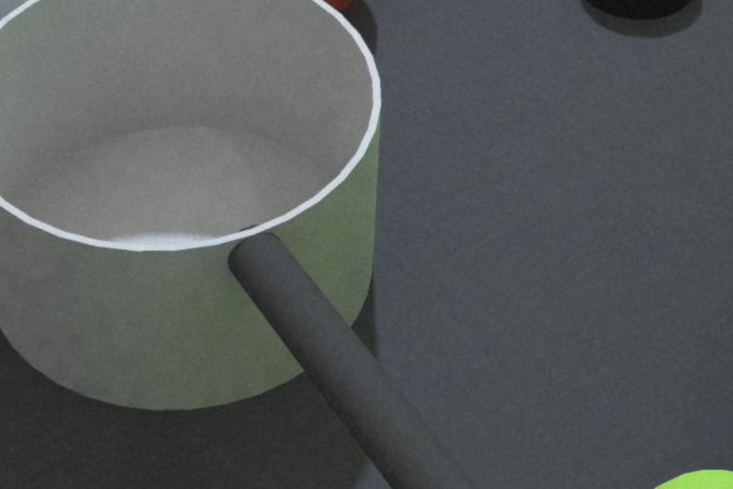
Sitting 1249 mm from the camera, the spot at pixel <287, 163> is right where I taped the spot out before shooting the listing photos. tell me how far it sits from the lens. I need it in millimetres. The camera is 1249 millimetres from the spot at pixel <287, 163>.
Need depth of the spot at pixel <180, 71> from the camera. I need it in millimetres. The depth is 1239 millimetres.
